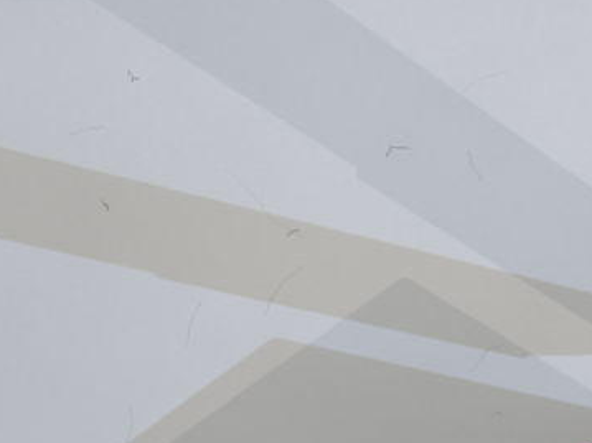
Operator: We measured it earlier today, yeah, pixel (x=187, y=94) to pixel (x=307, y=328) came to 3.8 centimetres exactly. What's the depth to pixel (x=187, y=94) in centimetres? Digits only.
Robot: 12.2
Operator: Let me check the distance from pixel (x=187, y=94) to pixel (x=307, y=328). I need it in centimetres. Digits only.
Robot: 3.8
